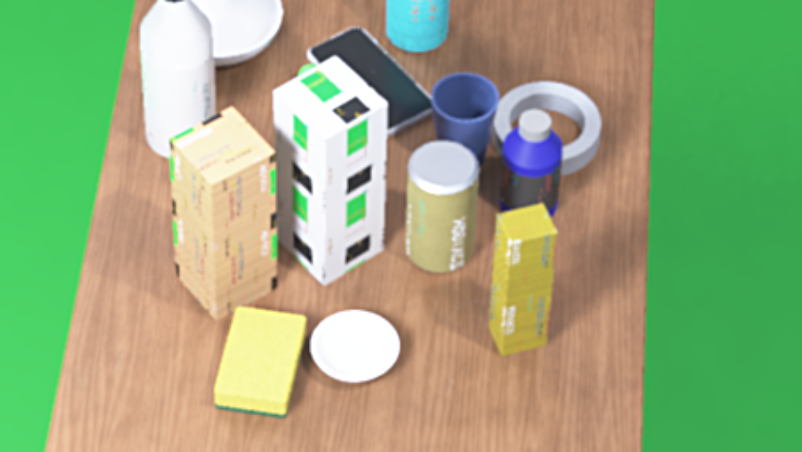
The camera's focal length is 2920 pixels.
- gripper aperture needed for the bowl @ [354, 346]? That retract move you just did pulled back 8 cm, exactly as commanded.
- 8 cm
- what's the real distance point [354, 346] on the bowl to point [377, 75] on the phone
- 35 cm
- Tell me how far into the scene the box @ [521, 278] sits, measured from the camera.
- 265 cm
